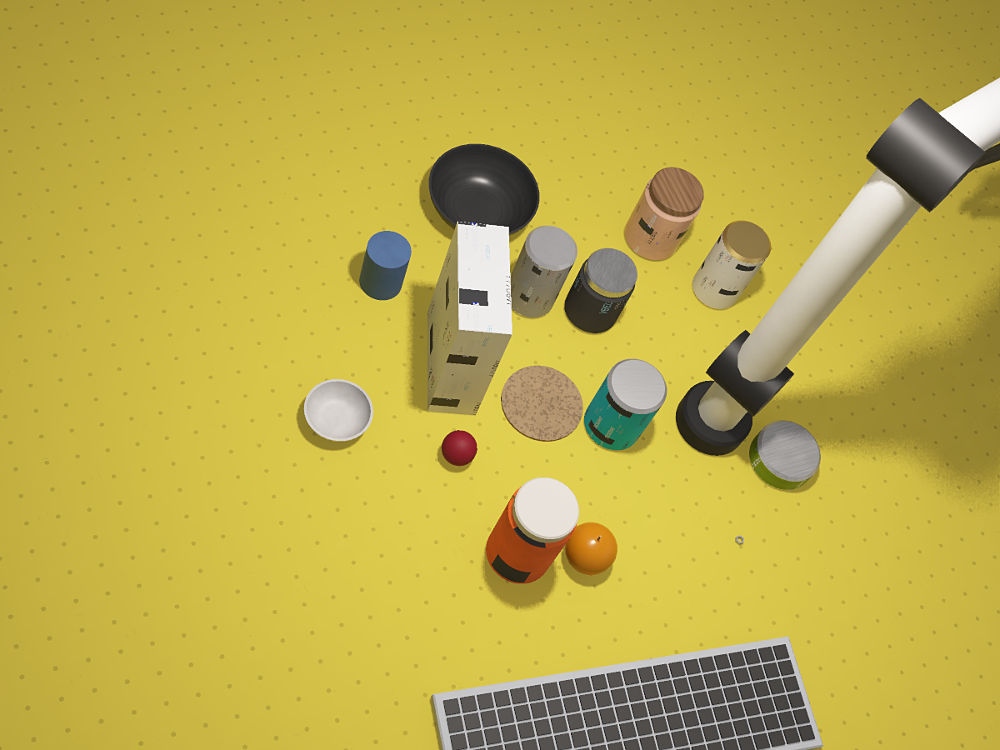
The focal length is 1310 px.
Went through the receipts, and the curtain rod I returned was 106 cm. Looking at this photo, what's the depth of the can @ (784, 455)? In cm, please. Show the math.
Actual span ≈ 8.4 cm
Opposite edges: (760, 431), (808, 479)
Apparent span = √((808 - 760)² + (479 - 431)²) = 68 px
Distance from the camera = focal length × actual span / apparent span = 1310 × 8.4 / 68 = 161.8 cm
